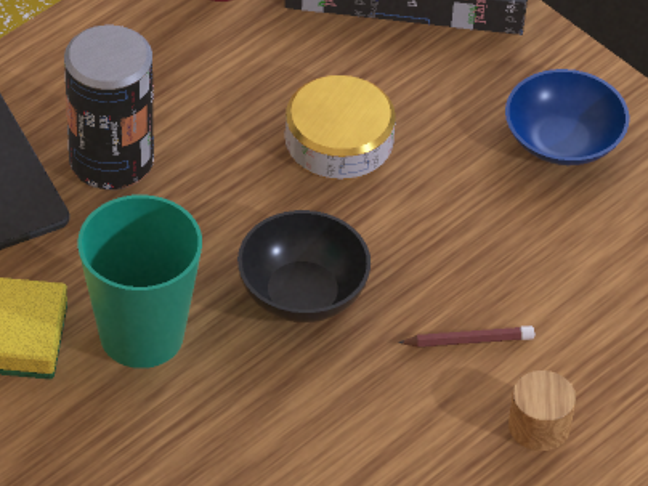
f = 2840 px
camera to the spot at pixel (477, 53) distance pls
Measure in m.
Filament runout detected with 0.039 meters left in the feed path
2.3

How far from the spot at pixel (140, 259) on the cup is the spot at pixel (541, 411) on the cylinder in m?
0.3

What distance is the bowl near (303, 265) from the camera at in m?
2.1

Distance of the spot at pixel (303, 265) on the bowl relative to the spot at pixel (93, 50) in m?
0.2

